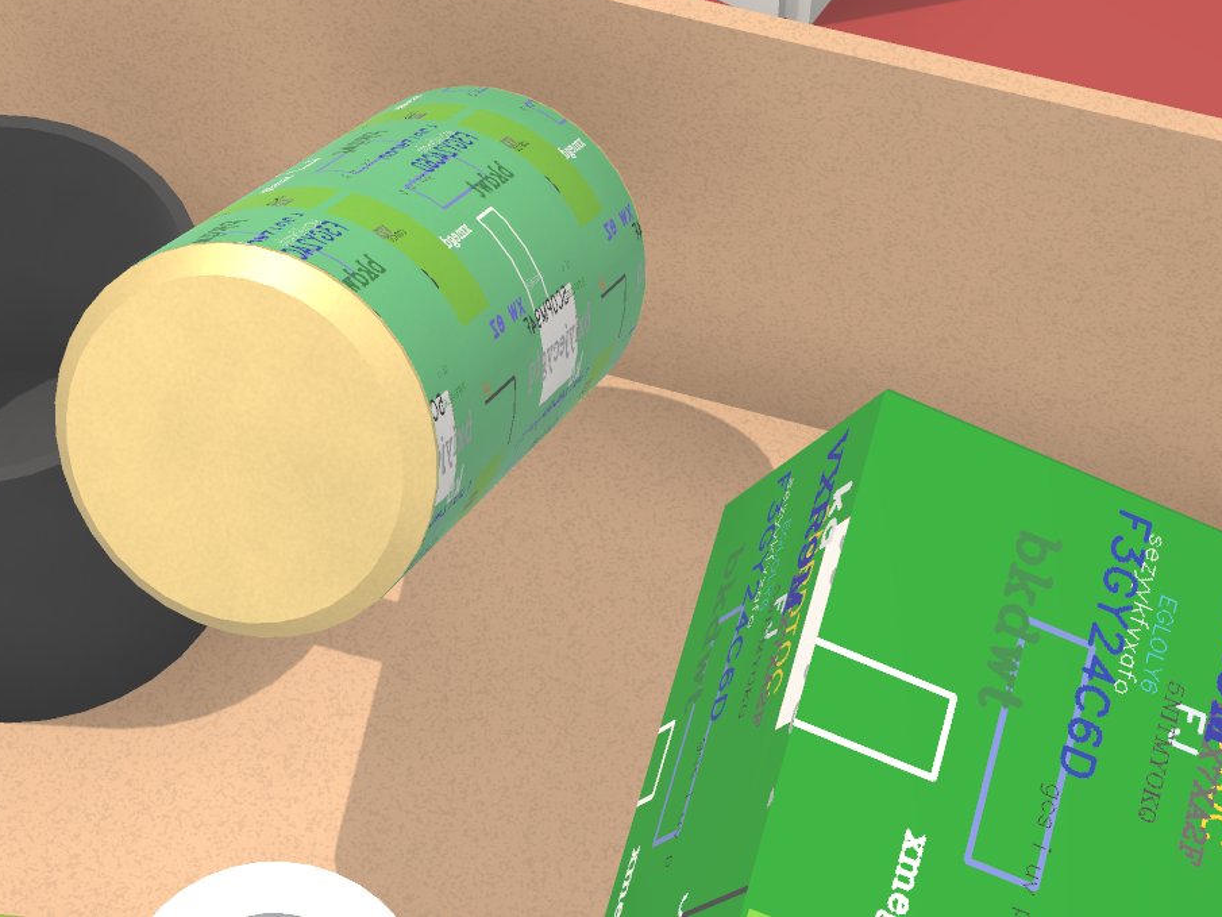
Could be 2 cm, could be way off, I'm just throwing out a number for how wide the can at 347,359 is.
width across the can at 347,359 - 6.4 cm
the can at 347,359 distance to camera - 49.9 cm
